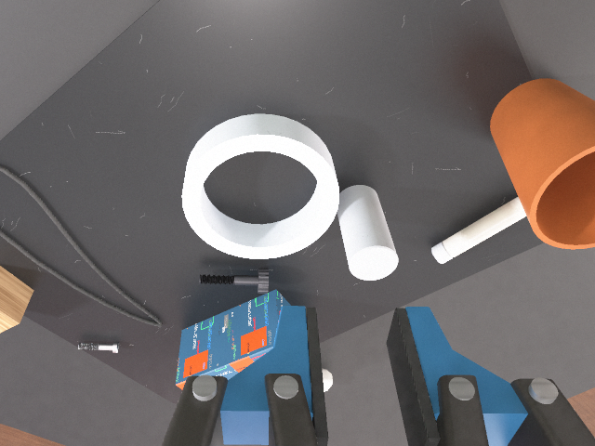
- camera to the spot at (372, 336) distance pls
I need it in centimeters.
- ~45.2 cm.
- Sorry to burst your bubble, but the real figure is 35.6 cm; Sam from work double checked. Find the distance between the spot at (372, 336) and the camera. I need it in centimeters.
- 35.6 cm.
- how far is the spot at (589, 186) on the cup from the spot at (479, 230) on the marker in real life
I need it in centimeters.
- ~6.3 cm.
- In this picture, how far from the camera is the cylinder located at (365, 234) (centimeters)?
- ~23.7 cm.
